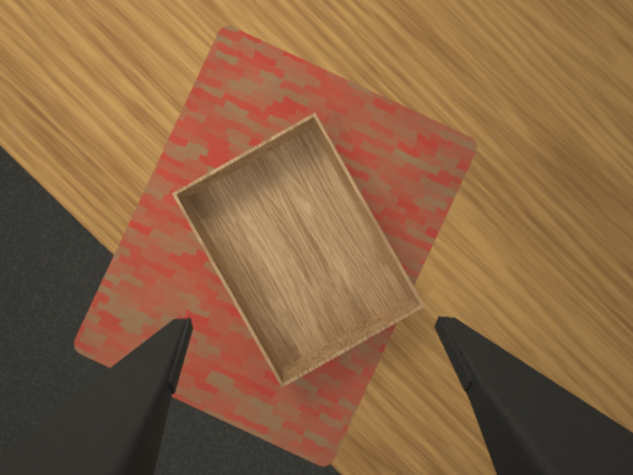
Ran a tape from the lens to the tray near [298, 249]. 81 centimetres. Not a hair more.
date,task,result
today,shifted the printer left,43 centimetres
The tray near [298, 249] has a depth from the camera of 81 centimetres.
